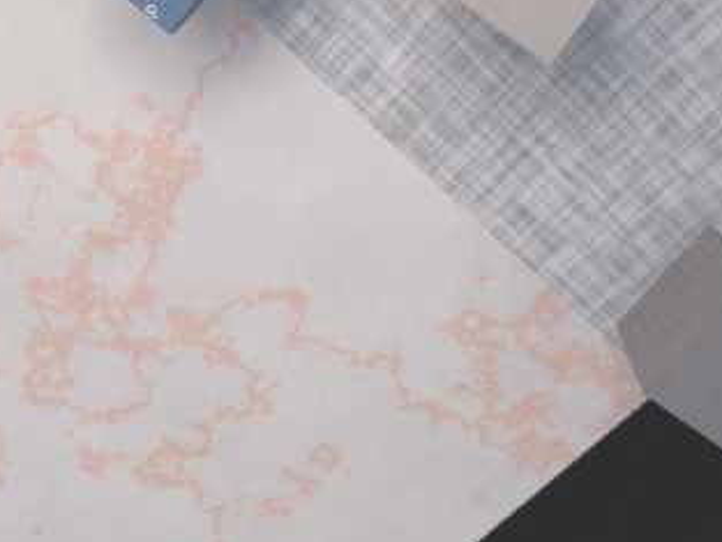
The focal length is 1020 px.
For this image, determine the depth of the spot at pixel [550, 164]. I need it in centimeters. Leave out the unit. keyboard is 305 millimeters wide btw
41.7

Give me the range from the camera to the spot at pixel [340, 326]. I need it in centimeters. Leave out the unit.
45.3

